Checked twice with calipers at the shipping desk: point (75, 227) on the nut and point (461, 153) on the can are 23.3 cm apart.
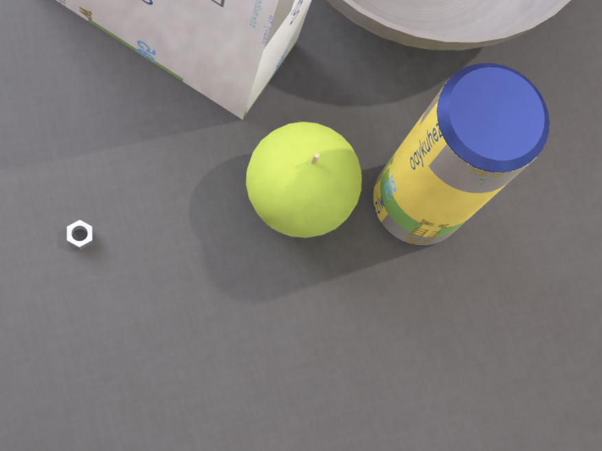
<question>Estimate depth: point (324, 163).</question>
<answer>58.8 cm</answer>
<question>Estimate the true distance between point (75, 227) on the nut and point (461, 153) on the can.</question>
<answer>23.3 cm</answer>
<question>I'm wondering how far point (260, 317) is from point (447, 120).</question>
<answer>17.7 cm</answer>
